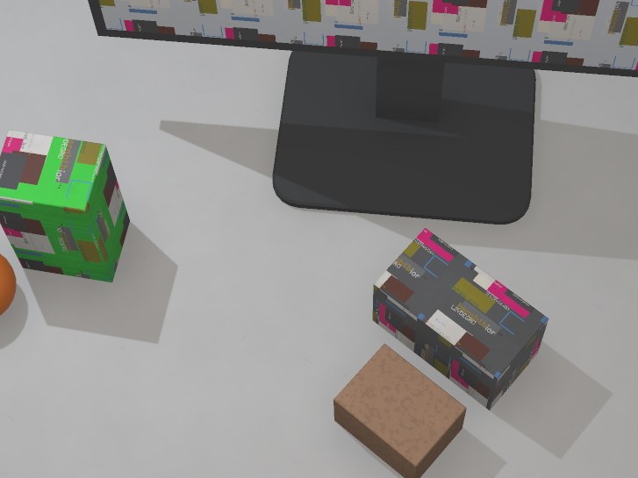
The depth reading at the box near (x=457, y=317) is 1032 mm.
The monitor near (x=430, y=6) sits 1017 mm from the camera.
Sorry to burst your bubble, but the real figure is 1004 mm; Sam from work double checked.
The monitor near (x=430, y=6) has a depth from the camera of 1004 mm.
